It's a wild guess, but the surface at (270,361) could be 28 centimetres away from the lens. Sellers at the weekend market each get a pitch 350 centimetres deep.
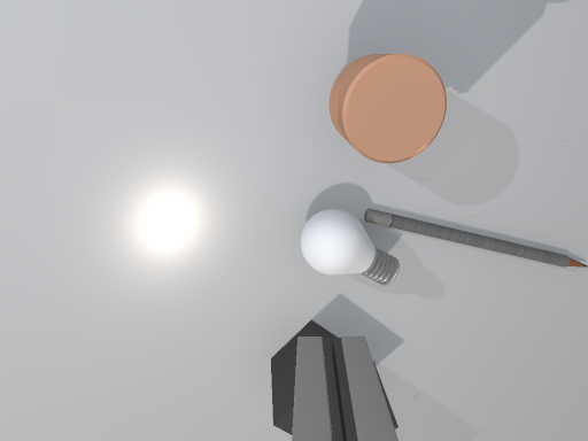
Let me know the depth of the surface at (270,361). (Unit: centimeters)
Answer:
25 centimetres
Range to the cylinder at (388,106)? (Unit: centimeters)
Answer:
15 centimetres
